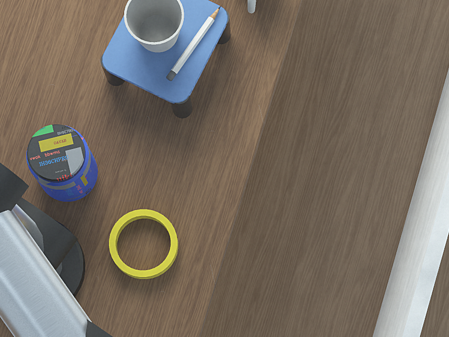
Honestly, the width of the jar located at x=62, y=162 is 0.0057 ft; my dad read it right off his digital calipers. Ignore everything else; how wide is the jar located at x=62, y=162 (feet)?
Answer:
About 0.3 ft, going by the photo. Is 0.0057 ft a typo?
